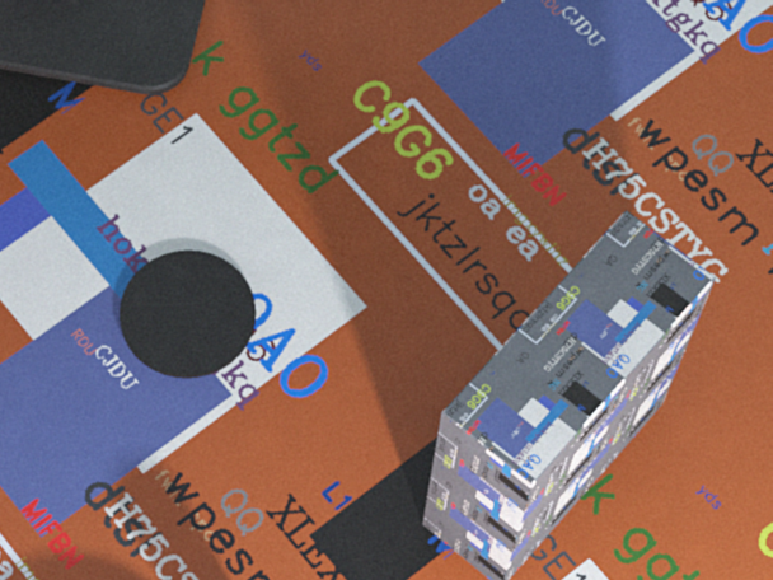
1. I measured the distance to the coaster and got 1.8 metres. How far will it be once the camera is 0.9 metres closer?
0.9 metres
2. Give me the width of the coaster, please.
0.11 metres
